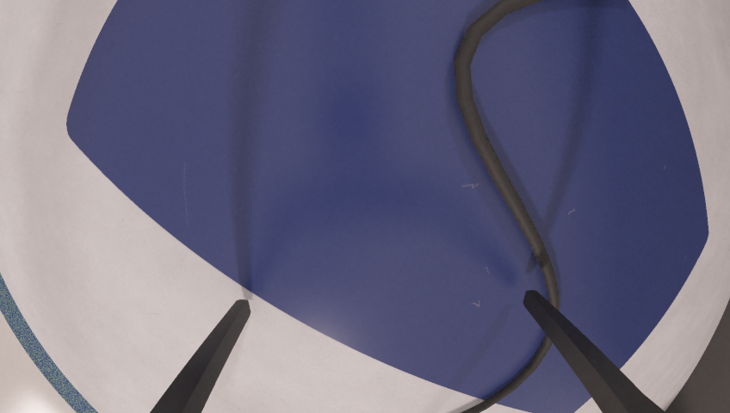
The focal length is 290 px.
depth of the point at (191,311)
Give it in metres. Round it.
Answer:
0.1 m from the camera.
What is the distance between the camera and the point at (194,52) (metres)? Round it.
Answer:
Roughly 0.07 m.
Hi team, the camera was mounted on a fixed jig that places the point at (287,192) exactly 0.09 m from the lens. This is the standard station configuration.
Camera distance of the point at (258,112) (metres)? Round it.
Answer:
The depth is 0.08 m.
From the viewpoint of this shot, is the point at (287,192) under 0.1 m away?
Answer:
yes
